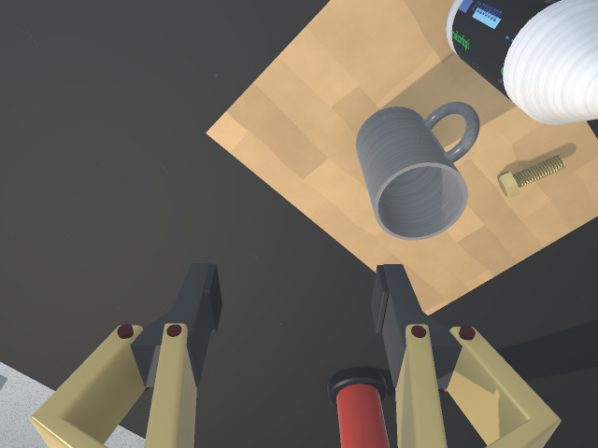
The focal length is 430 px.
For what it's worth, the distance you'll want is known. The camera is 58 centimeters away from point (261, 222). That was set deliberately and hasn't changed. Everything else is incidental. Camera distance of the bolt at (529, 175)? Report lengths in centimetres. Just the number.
52
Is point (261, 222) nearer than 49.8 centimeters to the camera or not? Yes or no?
No
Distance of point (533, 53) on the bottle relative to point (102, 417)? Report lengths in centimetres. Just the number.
32.5
